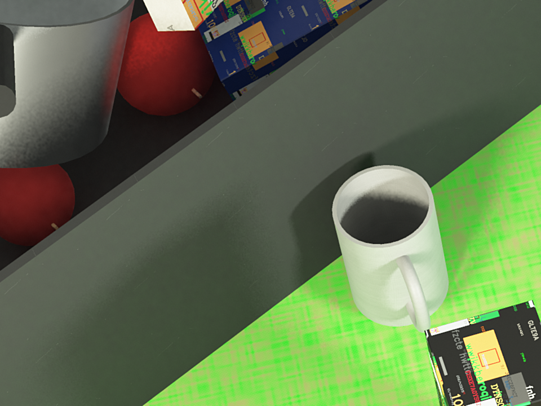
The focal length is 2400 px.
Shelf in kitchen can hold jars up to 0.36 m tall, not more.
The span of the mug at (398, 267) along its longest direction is 0.12 m.
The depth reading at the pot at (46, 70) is 1.71 m.
